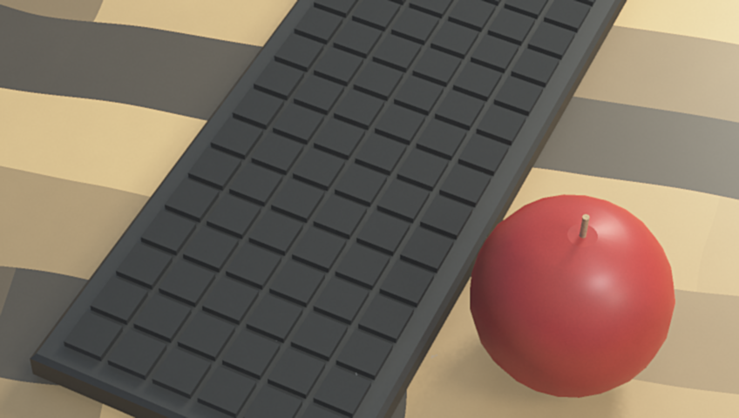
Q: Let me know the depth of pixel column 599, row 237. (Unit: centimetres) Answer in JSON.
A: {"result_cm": 64.4}
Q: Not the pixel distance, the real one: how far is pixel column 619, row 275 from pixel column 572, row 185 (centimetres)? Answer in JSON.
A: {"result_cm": 12.1}
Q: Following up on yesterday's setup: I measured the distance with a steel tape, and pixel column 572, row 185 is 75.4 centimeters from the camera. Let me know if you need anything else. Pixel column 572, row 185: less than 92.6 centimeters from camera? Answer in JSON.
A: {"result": true}
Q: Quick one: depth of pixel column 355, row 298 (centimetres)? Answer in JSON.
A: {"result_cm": 69}
